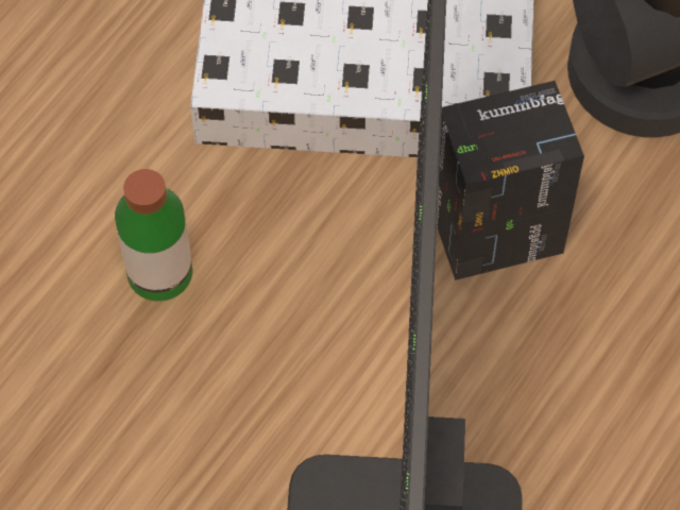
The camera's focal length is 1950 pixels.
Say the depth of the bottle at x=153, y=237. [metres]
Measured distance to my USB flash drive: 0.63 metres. In camera coordinates, the bottle at x=153, y=237 has a depth of 1.41 metres.
